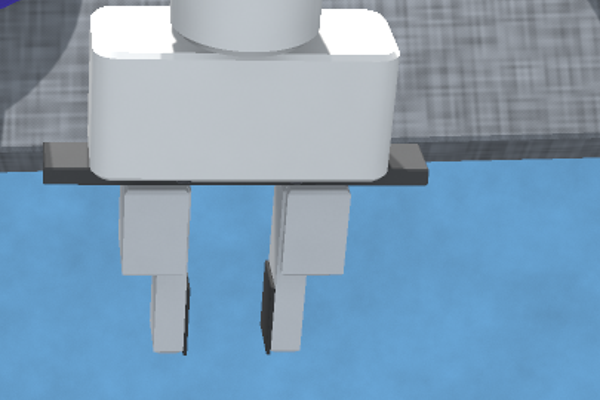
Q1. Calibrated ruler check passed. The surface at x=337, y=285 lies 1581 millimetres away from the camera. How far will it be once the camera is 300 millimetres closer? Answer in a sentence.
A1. Going by the figure you gave, it's 1281 millimetres.

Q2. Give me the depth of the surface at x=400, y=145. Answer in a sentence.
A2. The camera is 594 millimetres from the surface at x=400, y=145.

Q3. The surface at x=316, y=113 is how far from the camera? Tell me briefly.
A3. 556 millimetres from the camera.

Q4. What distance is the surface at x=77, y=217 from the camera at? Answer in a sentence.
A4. The camera is 1594 millimetres from the surface at x=77, y=217.

